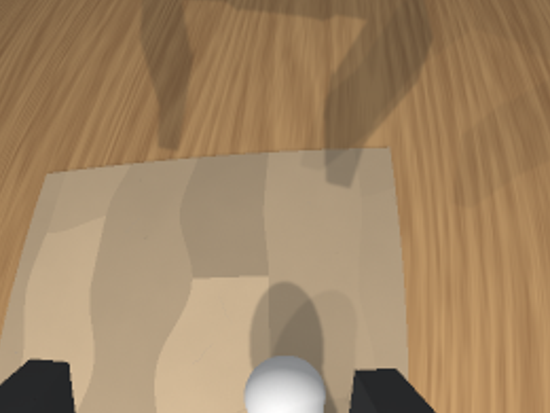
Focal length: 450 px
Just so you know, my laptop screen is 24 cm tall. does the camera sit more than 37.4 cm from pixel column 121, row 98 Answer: no
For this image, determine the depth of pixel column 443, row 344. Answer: It's about 17.2 cm away.
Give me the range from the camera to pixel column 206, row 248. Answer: Roughly 21 cm from the viewpoint.
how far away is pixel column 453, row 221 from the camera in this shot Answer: The depth is 20.1 cm.
